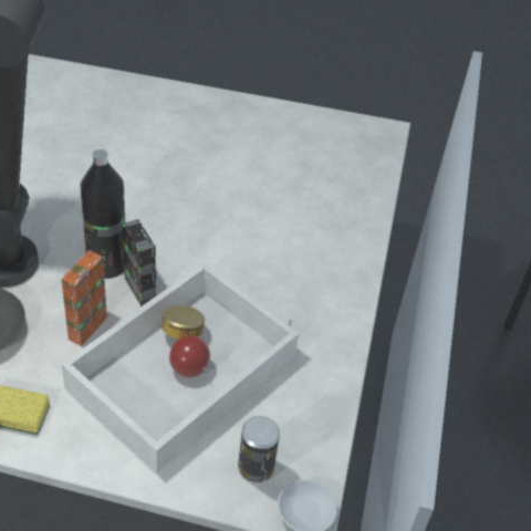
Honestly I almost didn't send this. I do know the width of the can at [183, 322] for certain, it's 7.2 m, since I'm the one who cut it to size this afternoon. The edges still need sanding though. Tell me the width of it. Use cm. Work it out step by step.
7.2 m can't be right, so I'll go by the picture.
Distance from the camera ≈ 183.8 cm
Edge pixels: (162, 322), (204, 322)
Apparent size = 204 - 162 = 42 px
Focal length ≈ 940 px
Real size = distance from the camera × apparent size / focal length = 183.8 × 42 / 940 = 8.2 cm
